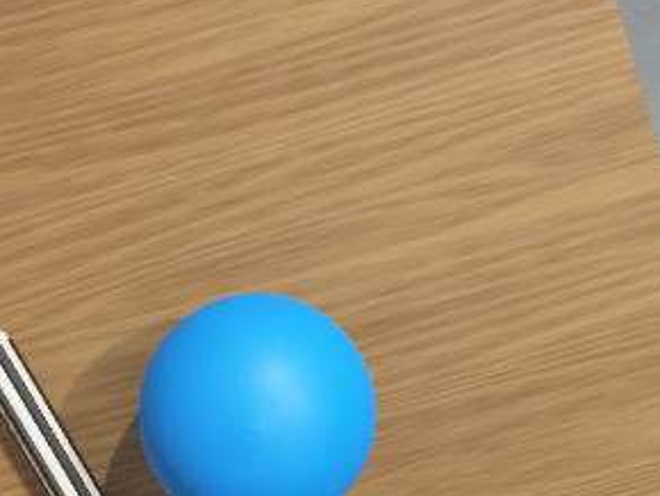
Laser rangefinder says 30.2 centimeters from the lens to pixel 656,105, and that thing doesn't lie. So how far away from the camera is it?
30.2 centimeters.
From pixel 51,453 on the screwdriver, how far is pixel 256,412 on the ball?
8.7 centimeters.
